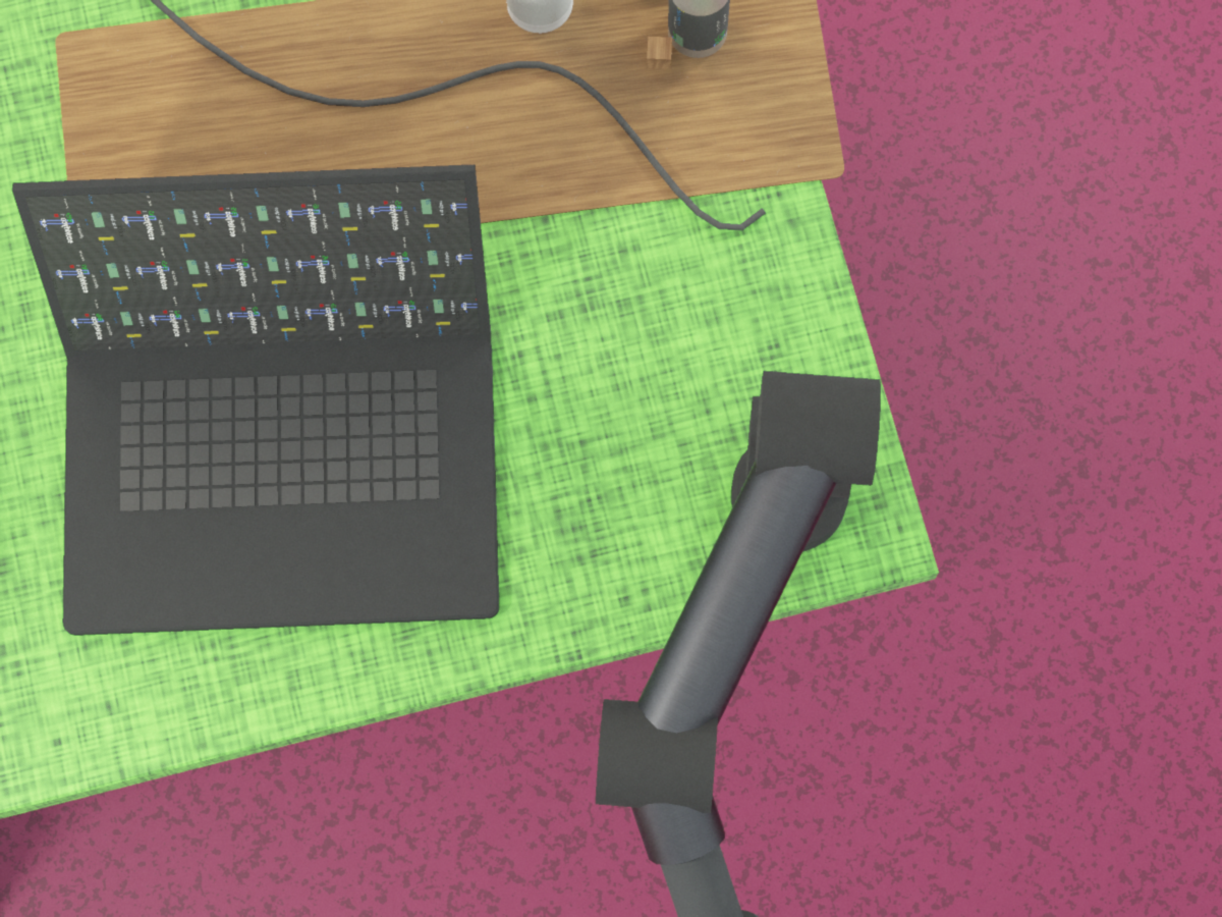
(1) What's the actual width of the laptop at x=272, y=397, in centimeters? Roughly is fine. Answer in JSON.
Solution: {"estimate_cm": 36}
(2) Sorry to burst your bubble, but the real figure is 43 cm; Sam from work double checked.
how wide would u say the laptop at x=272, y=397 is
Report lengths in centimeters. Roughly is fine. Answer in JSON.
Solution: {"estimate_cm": 43}
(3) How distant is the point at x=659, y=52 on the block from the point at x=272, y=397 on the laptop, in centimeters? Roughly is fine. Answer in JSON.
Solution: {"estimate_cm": 54}
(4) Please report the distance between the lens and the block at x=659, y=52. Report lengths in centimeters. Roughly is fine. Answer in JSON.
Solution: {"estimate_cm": 271}
